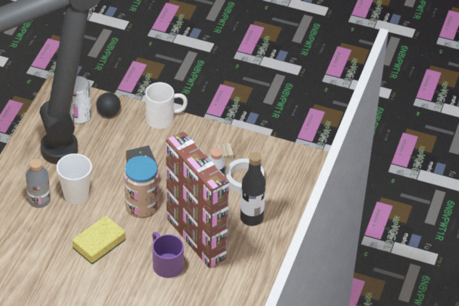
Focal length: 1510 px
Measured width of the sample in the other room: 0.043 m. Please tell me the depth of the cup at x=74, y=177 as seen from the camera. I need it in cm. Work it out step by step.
Real span ≈ 7.7 cm
Opposite edges: (59, 179), (90, 179)
Apparent span = 90 − 59 = 31 px
Depth = focal length × real span ÷ apparent span = 1510 × 7.7 ÷ 31 = 375.1 cm
